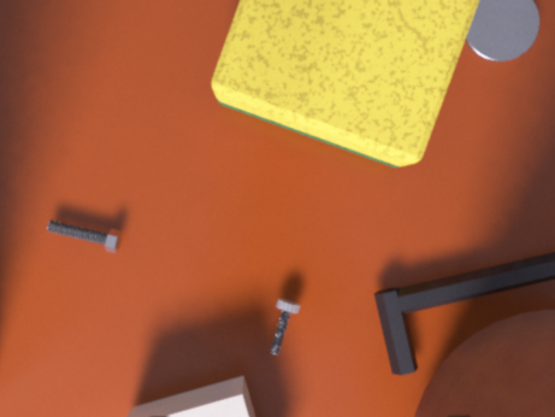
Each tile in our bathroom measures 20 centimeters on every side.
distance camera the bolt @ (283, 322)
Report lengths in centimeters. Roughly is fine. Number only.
20
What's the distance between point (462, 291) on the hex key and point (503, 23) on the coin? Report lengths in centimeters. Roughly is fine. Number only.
8
